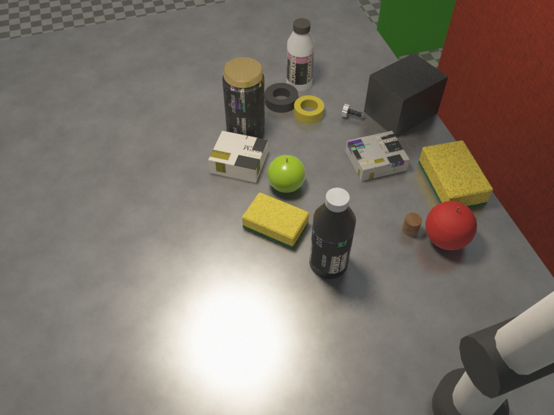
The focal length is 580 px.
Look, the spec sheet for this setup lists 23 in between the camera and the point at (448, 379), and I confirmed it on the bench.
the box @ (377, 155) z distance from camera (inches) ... 31
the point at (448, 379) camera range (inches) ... 23
